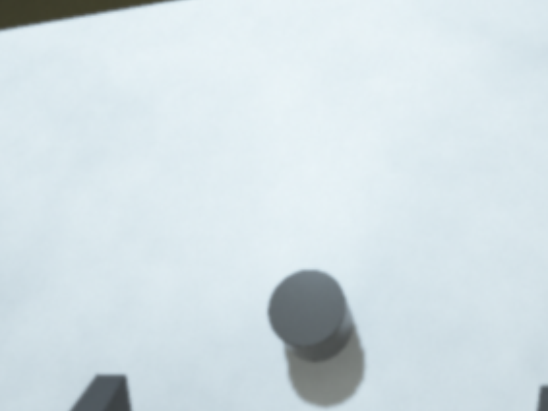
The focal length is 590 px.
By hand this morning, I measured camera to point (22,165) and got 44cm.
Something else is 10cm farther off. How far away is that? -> 54cm.
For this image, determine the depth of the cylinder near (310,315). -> 30.4cm.
